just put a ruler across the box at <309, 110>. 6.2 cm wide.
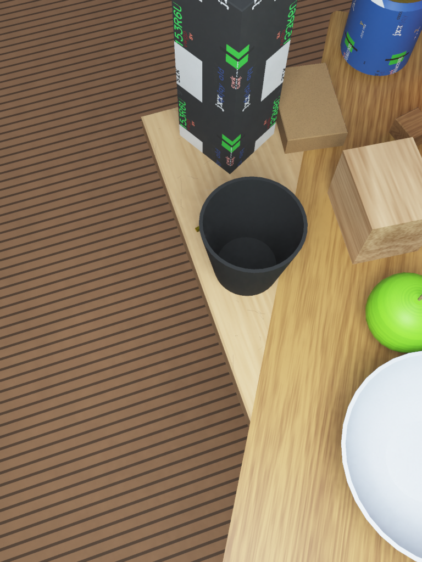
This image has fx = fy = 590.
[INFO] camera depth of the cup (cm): 55.4
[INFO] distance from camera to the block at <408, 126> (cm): 58.6
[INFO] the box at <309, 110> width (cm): 6.2
